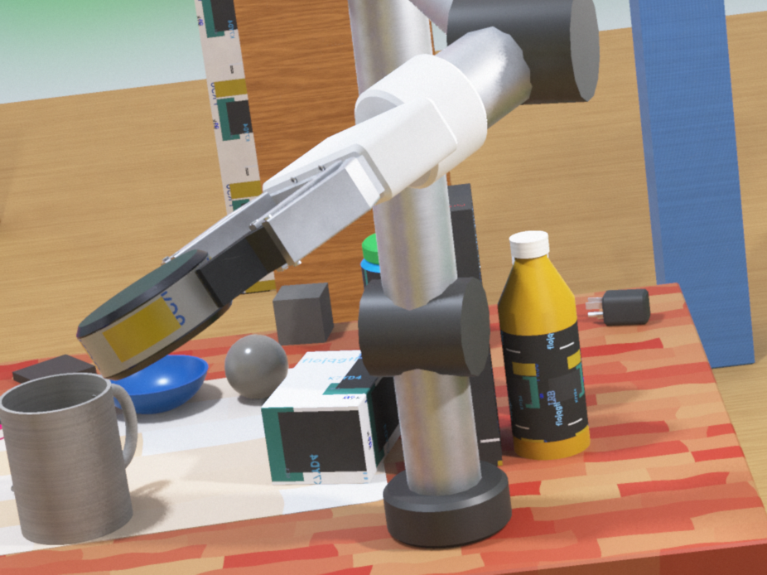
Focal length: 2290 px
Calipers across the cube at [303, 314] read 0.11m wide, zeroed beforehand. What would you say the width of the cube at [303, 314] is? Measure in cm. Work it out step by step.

True span ≈ 11.0 cm, as given
So the width is 11.0 cm.
